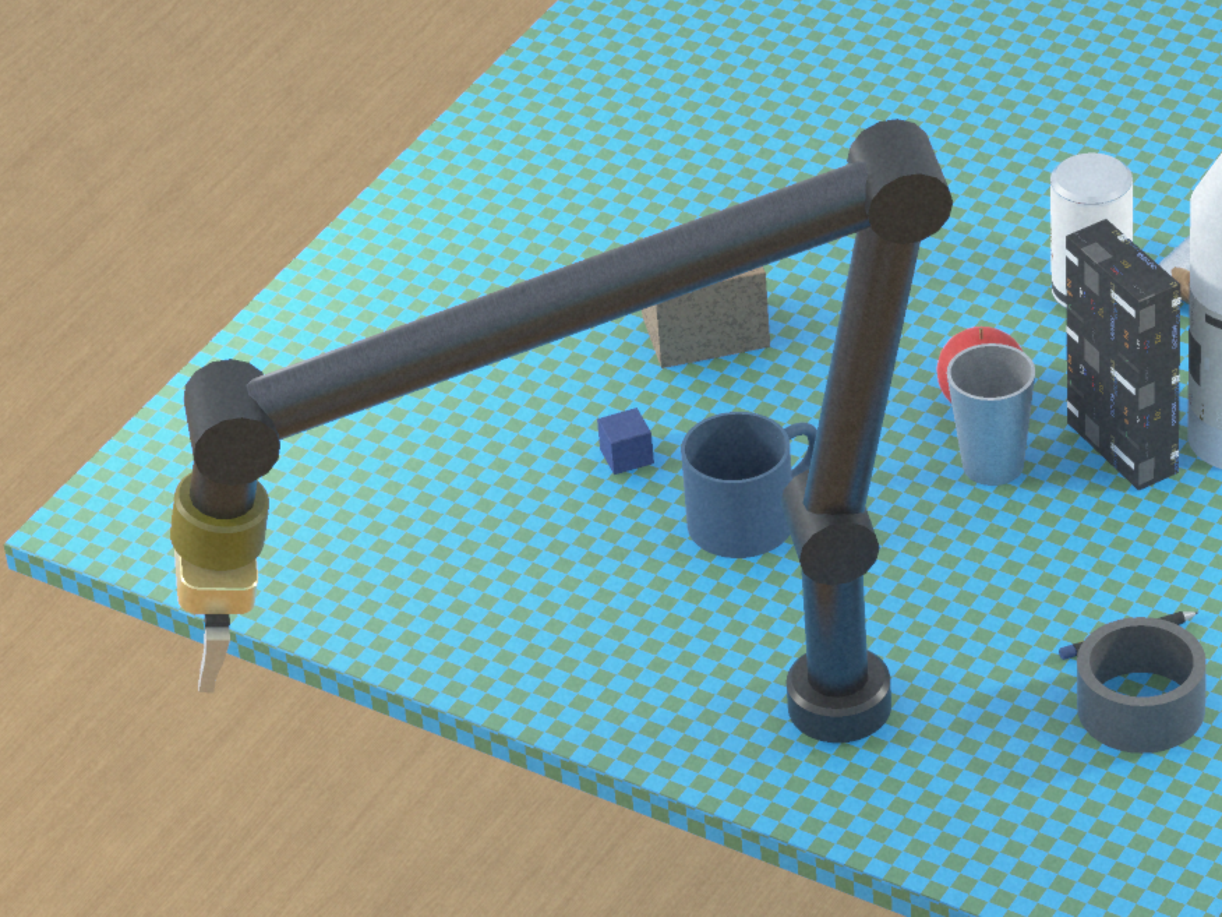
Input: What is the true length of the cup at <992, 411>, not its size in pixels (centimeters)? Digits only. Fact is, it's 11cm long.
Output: 11
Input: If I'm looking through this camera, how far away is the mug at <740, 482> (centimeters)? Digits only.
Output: 341
